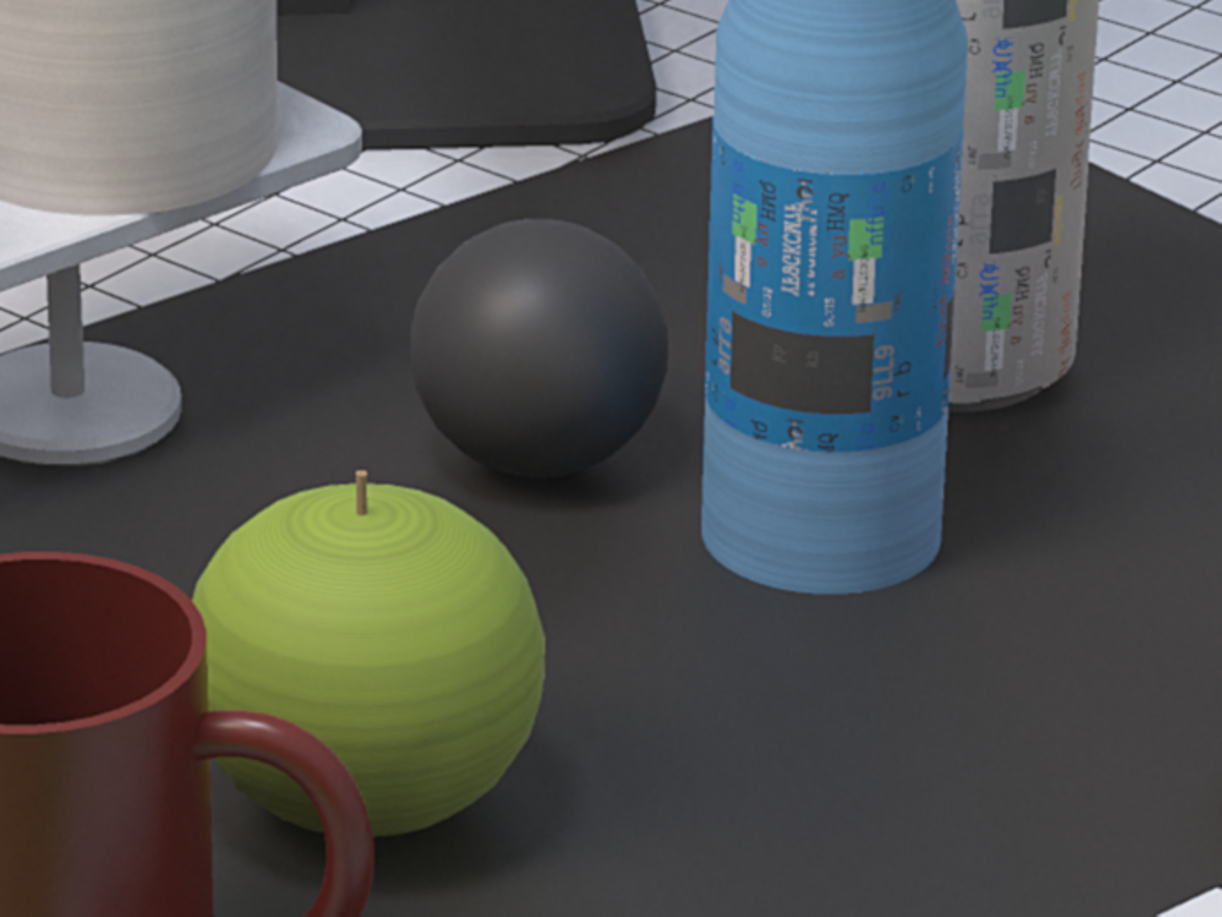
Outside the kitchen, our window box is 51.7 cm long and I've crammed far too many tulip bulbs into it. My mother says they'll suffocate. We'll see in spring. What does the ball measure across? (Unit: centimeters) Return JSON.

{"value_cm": 6.5}

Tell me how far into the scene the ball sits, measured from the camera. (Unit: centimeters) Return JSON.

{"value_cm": 118.7}

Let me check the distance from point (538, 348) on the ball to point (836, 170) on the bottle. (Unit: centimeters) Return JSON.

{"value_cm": 10.4}

